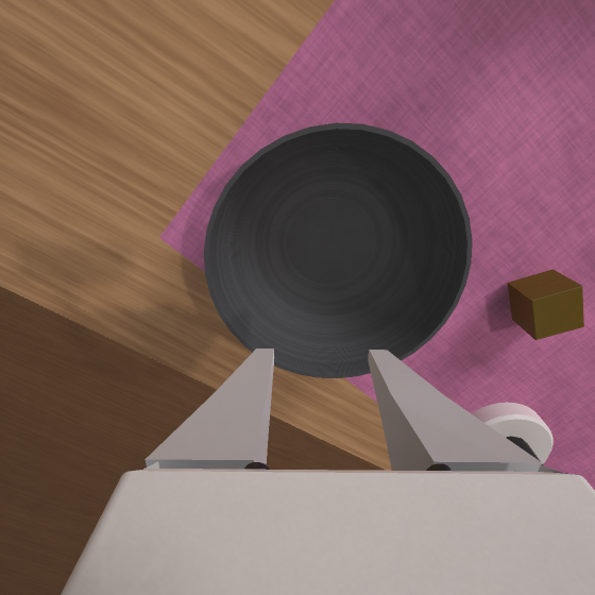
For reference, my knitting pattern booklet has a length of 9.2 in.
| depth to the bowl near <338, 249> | 11.8 in |
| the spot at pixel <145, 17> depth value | 9.5 in |
